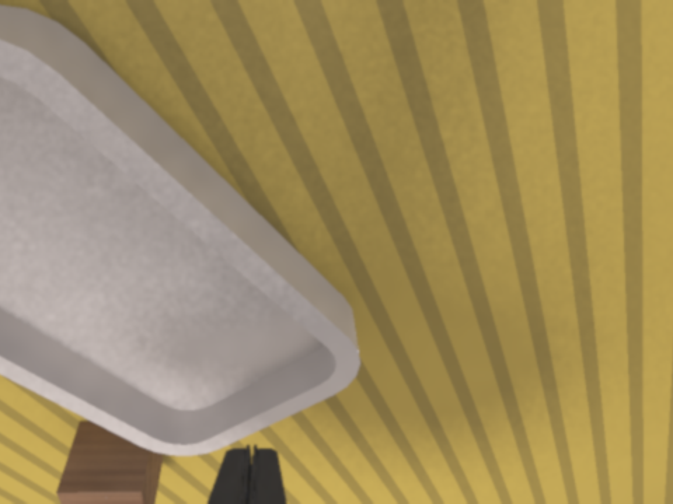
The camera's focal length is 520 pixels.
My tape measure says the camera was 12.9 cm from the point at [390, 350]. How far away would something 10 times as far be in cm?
129 centimeters
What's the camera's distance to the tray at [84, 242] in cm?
~9.7 centimeters
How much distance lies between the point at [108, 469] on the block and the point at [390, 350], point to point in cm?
~7.7 centimeters
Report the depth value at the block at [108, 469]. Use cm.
~12.8 centimeters
